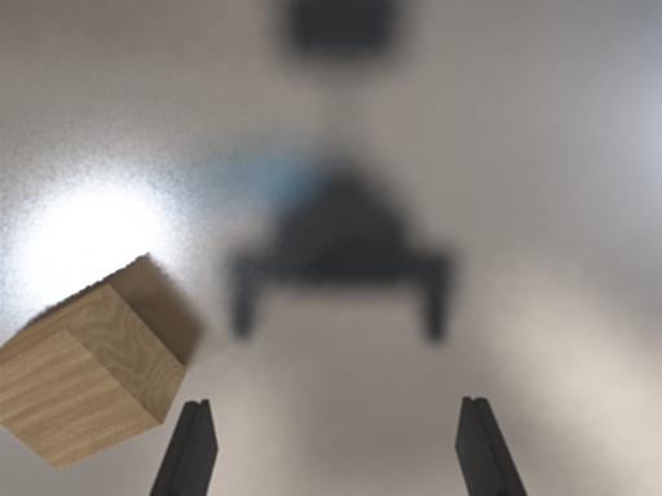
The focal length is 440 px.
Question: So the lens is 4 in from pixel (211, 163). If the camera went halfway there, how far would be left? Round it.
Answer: 2 in

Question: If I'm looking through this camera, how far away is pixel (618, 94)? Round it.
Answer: 4 in

